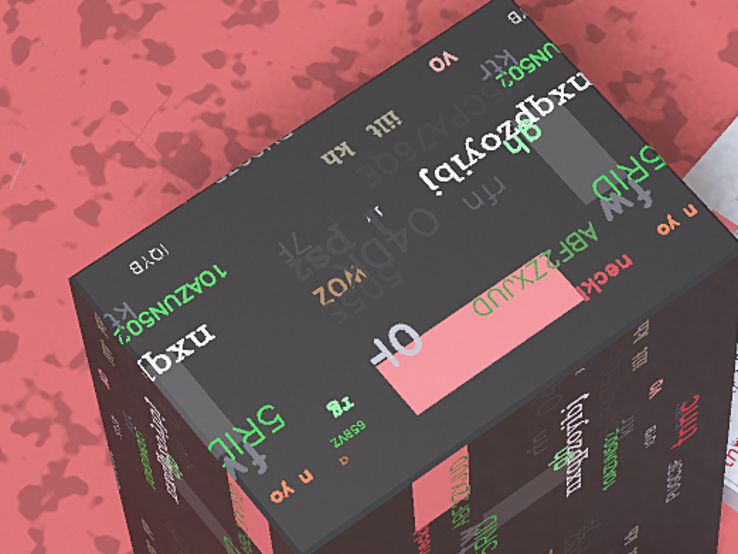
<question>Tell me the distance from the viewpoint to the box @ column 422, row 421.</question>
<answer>58.5 centimetres</answer>
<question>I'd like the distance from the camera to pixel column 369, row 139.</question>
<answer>61.1 centimetres</answer>
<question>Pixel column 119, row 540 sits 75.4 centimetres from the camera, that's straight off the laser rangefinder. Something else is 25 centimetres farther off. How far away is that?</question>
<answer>100.4 centimetres</answer>
